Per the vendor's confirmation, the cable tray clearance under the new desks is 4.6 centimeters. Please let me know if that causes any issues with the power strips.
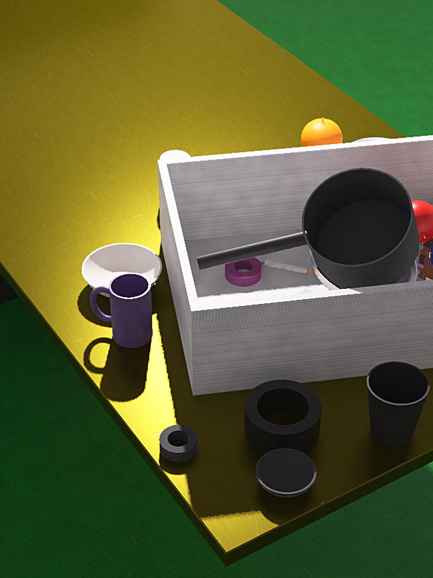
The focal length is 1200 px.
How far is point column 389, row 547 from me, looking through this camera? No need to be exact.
about 279 centimeters
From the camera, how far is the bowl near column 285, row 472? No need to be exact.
about 172 centimeters
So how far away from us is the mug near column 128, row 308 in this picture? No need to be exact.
about 188 centimeters
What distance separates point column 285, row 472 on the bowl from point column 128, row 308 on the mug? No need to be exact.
about 37 centimeters
